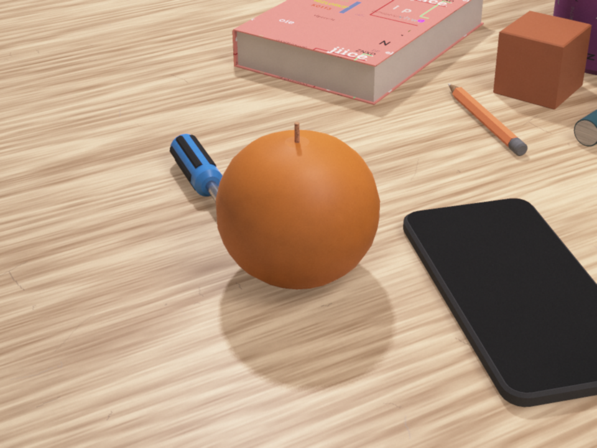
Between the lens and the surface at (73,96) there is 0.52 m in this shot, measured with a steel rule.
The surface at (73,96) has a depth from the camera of 0.52 m.
